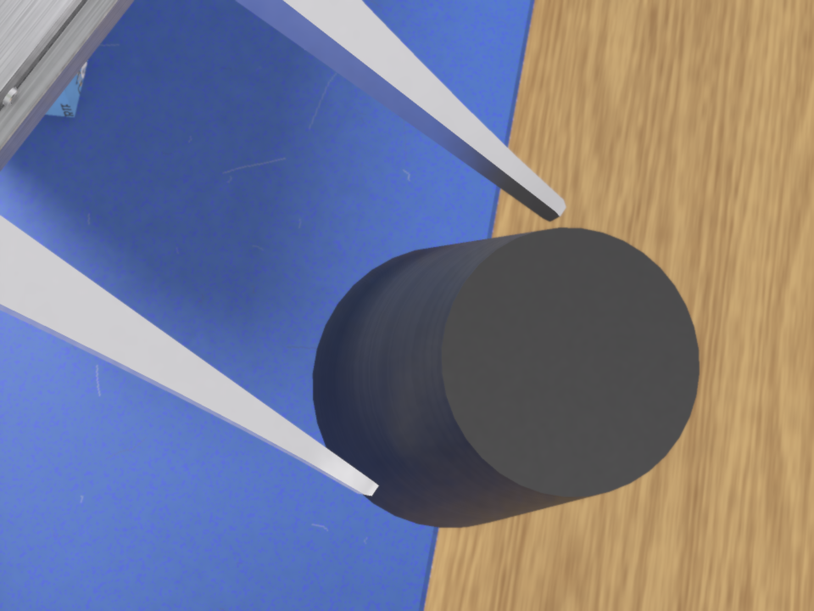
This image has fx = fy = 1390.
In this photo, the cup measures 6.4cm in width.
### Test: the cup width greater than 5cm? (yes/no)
yes

